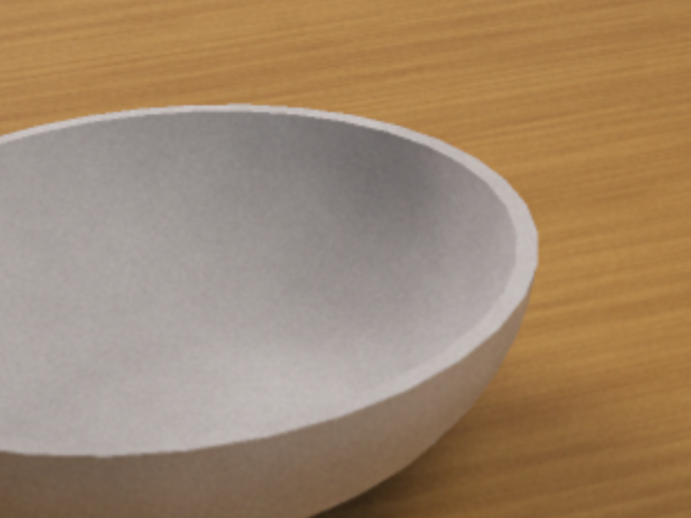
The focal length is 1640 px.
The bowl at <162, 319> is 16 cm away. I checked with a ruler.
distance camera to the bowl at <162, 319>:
16 cm
